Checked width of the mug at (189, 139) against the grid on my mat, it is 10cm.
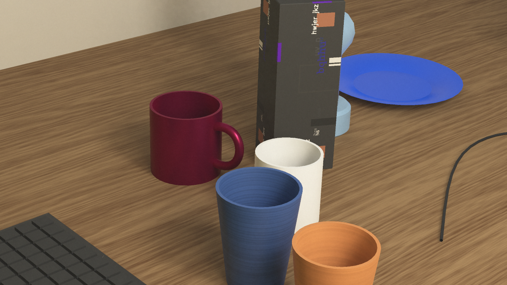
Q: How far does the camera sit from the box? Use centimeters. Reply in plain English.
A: It's 98.4cm away.
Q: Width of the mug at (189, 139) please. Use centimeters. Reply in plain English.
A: From what you told me, 10cm.
